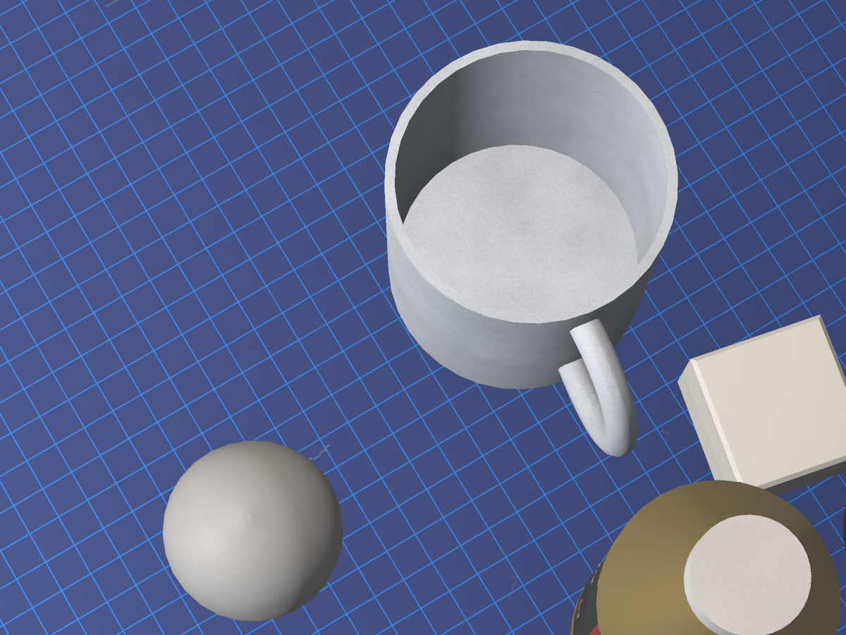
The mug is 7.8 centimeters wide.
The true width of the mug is 7.8 centimeters.
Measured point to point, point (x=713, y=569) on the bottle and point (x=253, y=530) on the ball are 17.6 centimeters apart.
